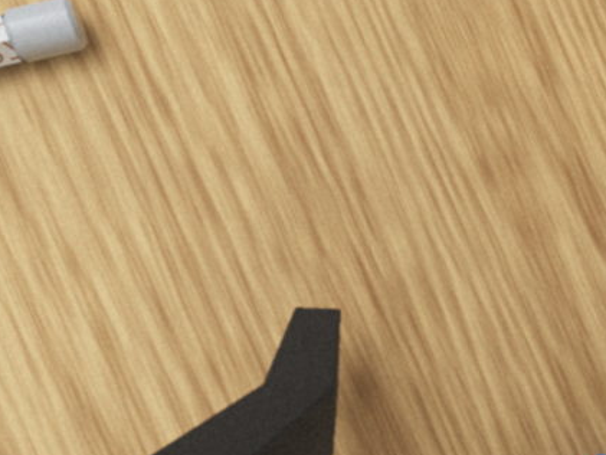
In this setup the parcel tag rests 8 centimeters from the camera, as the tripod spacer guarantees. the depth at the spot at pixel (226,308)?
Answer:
13.4 centimeters
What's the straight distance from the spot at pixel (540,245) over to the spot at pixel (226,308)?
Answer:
7.2 centimeters
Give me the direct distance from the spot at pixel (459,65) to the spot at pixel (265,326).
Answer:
7.3 centimeters
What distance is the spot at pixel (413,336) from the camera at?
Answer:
13.5 centimeters
